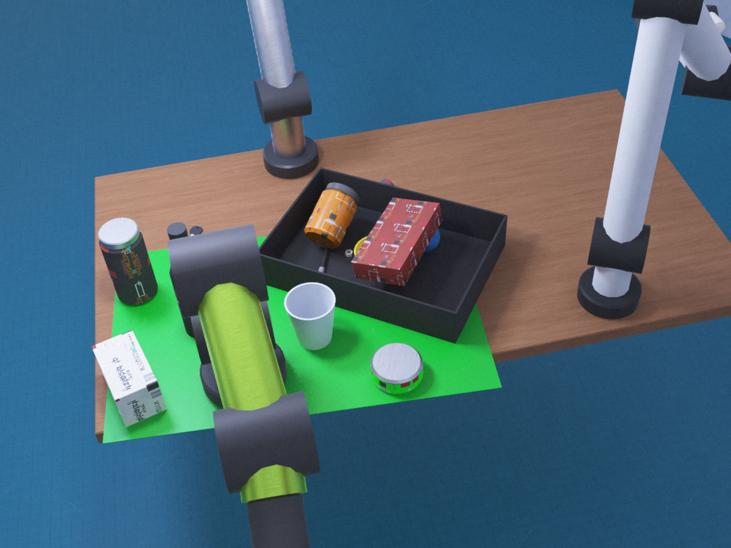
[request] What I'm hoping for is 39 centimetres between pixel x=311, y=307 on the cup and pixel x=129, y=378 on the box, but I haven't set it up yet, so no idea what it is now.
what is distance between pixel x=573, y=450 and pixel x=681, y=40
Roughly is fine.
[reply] 113 centimetres
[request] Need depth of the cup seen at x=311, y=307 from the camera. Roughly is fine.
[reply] 155 centimetres
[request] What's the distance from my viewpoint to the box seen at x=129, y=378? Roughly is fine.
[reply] 142 centimetres
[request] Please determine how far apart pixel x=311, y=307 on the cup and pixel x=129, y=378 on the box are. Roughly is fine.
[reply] 32 centimetres
